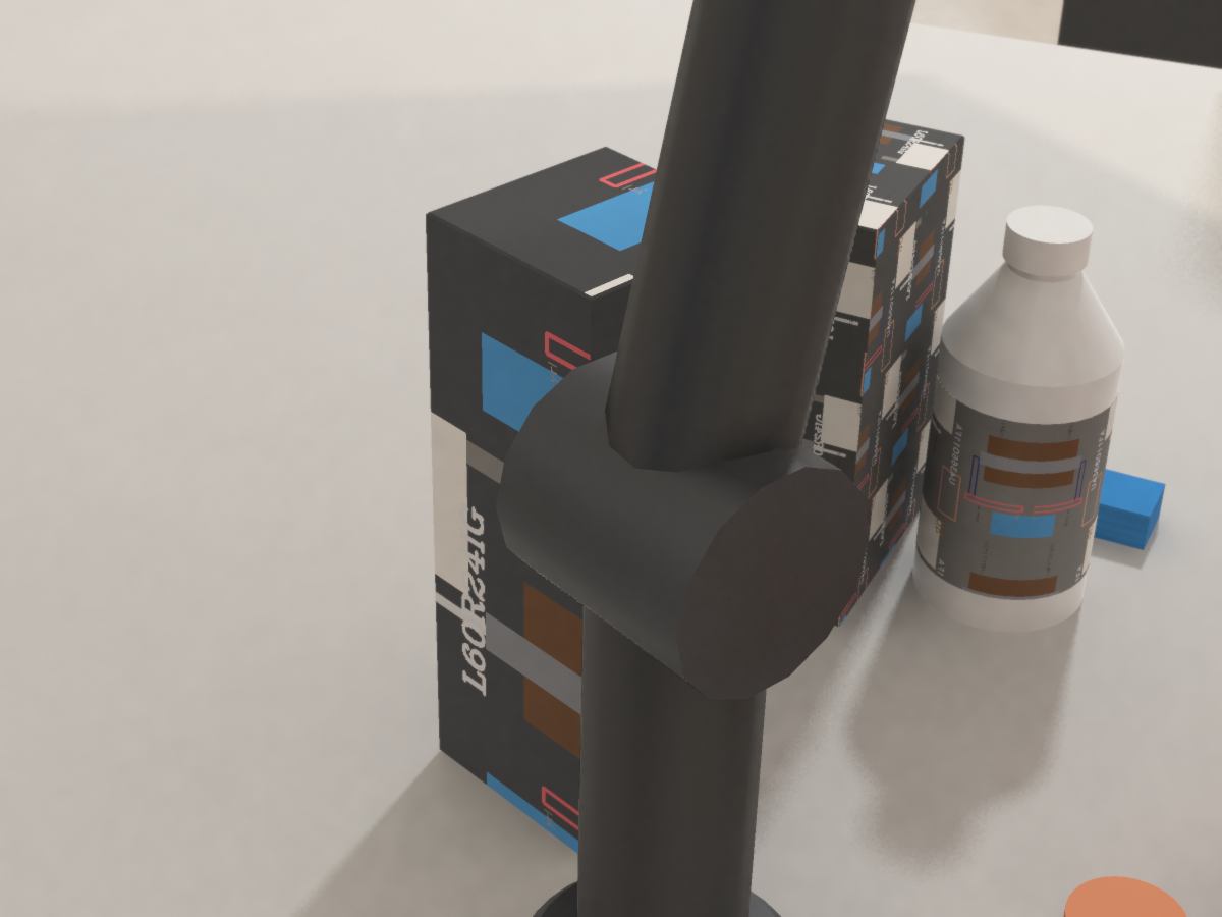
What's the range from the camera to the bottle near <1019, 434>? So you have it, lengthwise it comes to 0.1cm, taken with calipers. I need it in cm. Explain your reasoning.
0.1cm can't be right, so I'll go by the picture.
Physical size ≈ 16.1 cm
Edges: (986, 628), (1055, 207)
Size in the image = sqrt((1055 - 986)^2 + (628 - 207)^2) = 427 px
Focal length ≈ 2150 px
Distance from the camera = focal length * physical size / size in the image = 2150 * 16.1 / 427 = 81.1 cm
